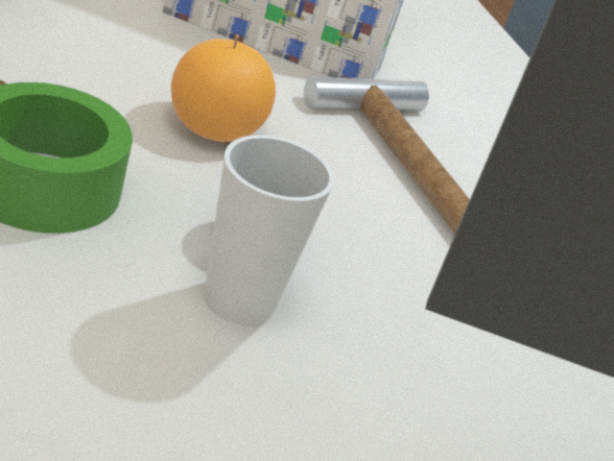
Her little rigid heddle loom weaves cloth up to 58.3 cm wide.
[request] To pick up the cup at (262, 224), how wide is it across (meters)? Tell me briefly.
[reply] In reality, the cup at (262, 224) is 0.057 meters wide.
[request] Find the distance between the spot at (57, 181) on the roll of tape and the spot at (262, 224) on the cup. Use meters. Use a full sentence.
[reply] Between the spot at (57, 181) on the roll of tape and the spot at (262, 224) on the cup, the distance is 0.143 meters.
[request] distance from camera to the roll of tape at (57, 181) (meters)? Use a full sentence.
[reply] The camera sees the roll of tape at (57, 181) at a depth of 0.7 meters.
